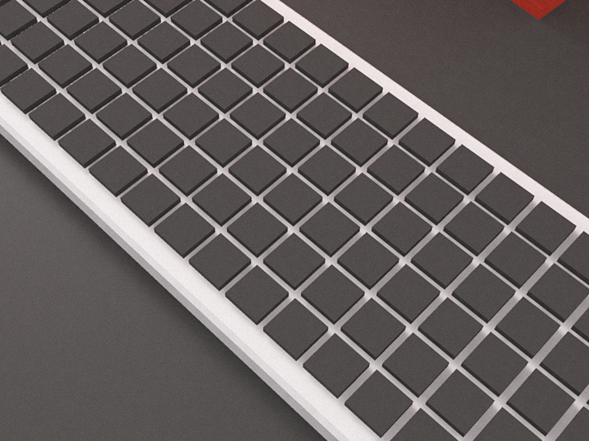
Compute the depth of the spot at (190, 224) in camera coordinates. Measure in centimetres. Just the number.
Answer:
31.3
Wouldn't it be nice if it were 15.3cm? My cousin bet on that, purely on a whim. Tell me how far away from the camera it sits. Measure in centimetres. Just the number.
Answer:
31.3
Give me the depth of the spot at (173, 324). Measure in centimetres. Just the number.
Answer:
31
